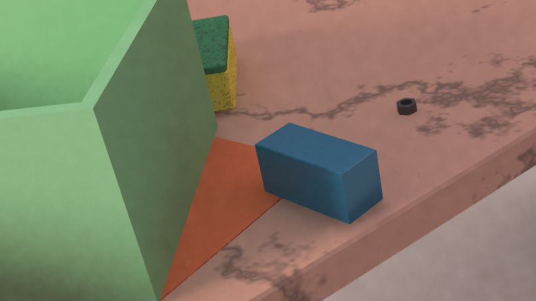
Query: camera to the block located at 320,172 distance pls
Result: Around 51.1 centimetres
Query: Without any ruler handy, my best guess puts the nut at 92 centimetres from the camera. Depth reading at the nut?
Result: Around 61.6 centimetres
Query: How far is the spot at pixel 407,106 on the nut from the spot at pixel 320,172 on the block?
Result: Around 13.1 centimetres
